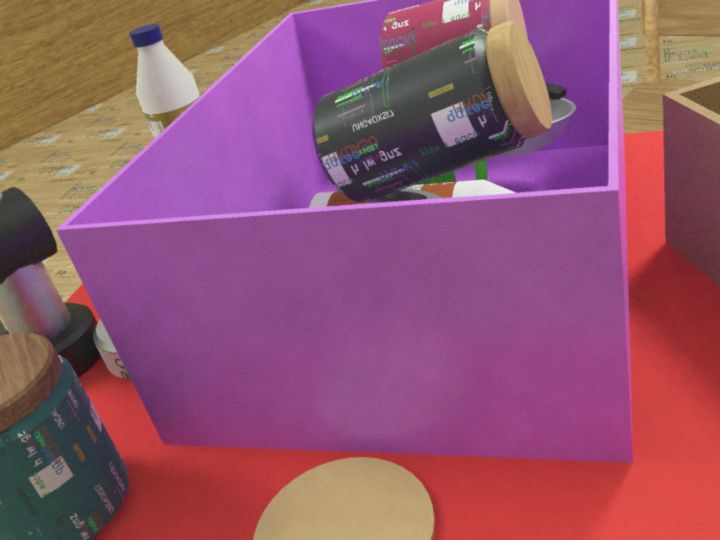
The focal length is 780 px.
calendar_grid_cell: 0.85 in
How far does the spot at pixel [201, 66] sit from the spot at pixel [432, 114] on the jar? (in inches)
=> 163.2 in
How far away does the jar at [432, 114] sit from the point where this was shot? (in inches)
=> The camera is 18 in from the jar at [432, 114].
